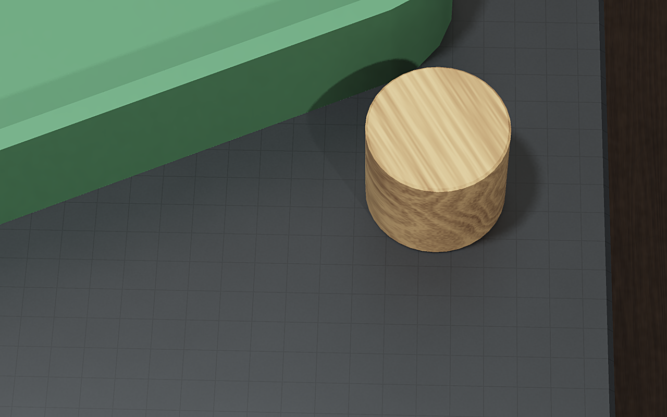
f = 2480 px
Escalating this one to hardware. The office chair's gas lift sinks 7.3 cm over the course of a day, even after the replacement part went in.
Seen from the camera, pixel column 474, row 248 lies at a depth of 80.4 cm.
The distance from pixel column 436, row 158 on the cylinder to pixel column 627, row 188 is 83.5 cm.
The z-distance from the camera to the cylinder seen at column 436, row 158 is 77.3 cm.
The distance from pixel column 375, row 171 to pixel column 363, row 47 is 5.1 cm.
